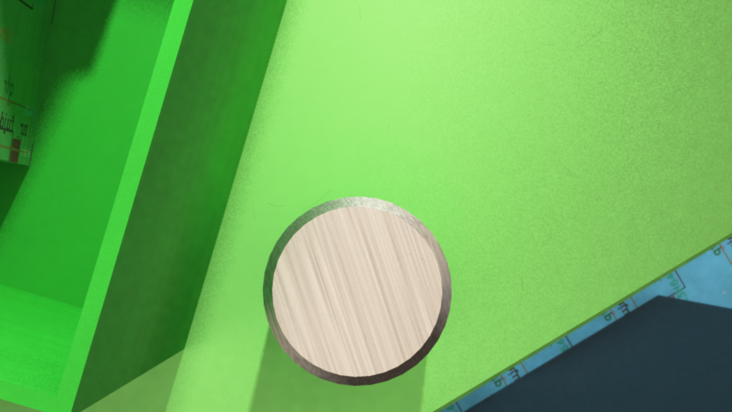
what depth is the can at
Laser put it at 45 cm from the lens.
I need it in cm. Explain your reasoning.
Distance from the camera = 45.0 cm, as given
No estimate is needed, so the answer is 45.0 cm.
